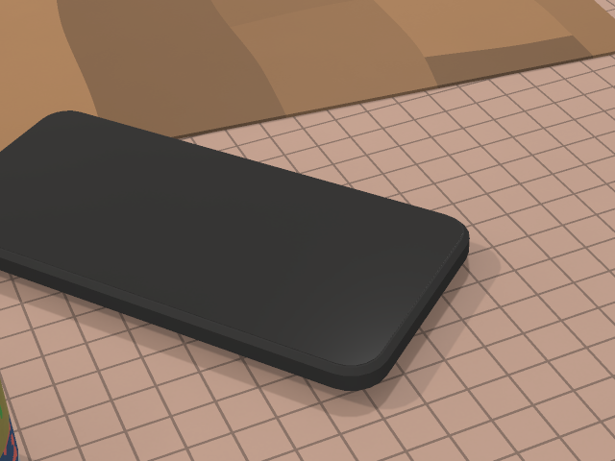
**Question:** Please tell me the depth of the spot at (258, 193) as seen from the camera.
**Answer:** Around 357 mm.

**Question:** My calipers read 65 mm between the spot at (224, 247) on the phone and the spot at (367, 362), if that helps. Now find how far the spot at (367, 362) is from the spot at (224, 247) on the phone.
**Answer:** Straight line: 65 mm.

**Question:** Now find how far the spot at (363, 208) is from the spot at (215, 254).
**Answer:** Straight line: 49 mm.

